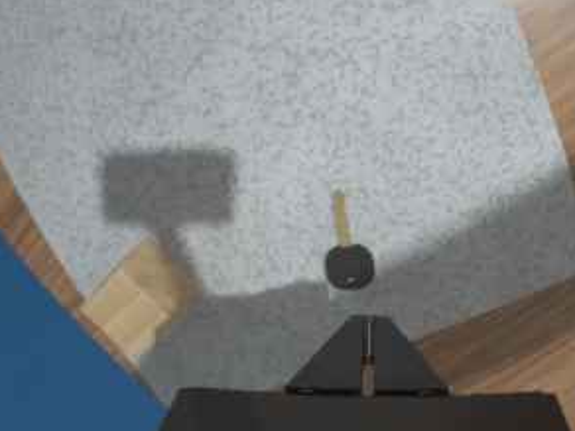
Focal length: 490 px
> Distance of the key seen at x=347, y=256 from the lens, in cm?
27.3 centimetres
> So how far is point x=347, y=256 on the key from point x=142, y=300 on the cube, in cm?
11.6 centimetres
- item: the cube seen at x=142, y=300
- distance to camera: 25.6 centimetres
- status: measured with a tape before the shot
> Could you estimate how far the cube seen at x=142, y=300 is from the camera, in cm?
25.6 centimetres
